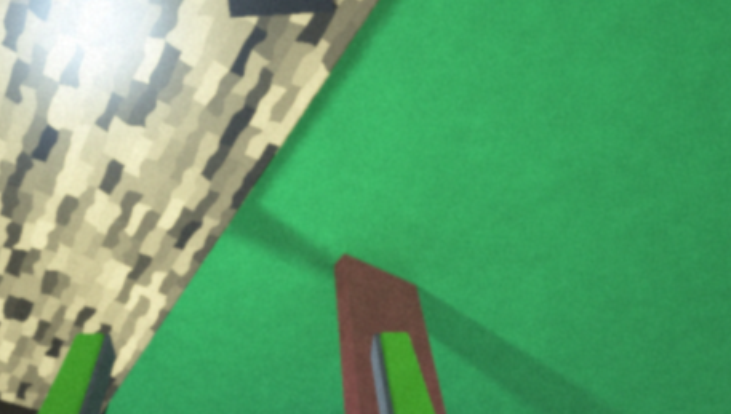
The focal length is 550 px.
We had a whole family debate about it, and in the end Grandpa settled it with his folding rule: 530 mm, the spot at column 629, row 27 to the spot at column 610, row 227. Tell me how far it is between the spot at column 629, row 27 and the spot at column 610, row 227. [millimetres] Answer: 530 mm
